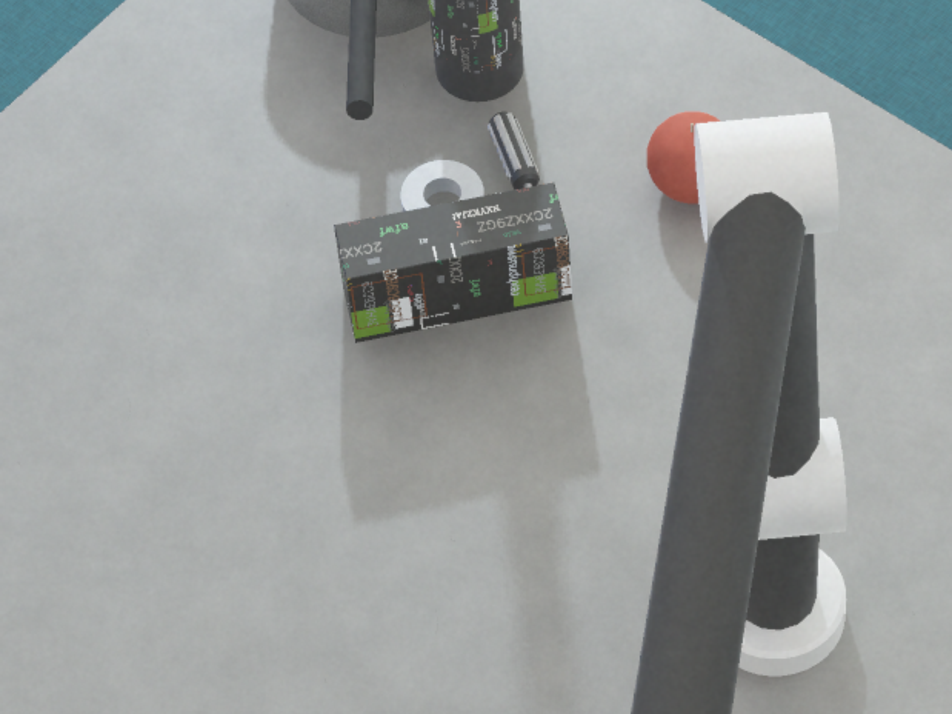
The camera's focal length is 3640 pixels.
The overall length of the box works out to 18cm.
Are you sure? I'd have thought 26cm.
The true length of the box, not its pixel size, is 18cm.
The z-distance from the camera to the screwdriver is 304cm.
